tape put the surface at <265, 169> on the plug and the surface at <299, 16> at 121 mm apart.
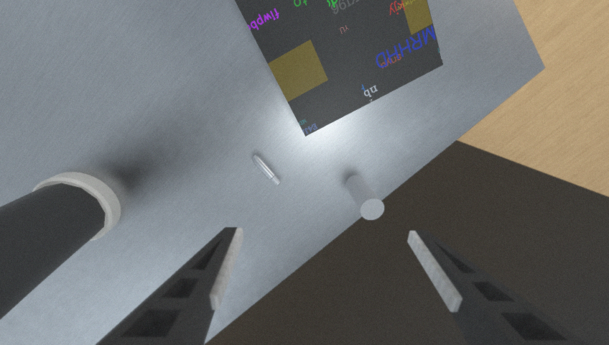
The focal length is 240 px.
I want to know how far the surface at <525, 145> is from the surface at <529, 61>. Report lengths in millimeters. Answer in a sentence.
I get 768 mm.
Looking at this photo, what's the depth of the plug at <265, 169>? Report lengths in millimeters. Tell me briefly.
Depth: 220 mm.
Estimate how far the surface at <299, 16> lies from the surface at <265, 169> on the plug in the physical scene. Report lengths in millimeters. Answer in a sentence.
I get 121 mm.
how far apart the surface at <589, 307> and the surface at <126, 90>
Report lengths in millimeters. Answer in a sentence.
I get 465 mm.
